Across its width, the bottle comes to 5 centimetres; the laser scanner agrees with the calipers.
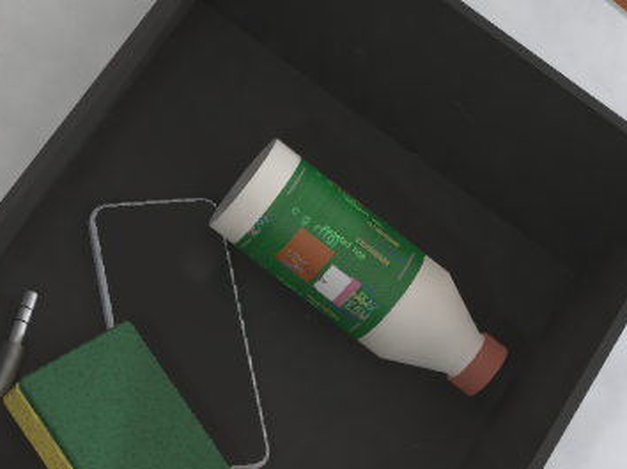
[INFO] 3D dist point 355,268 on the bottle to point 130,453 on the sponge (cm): 14
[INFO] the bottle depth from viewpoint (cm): 86
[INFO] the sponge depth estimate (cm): 83
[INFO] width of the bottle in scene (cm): 5
